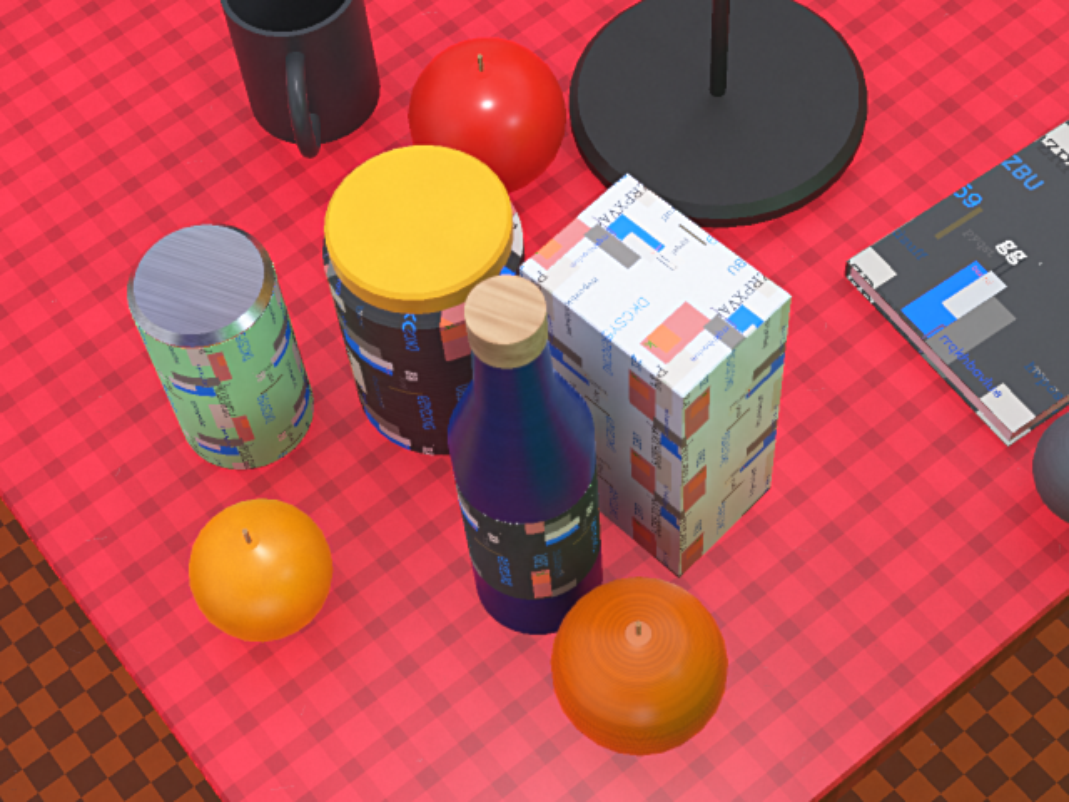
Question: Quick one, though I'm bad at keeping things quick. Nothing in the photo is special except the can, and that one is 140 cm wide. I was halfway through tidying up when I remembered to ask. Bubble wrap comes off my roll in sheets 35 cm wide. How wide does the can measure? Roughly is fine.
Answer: About 6 cm, going by the photo. Is 140 cm a typo?

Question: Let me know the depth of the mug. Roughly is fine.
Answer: 98 cm

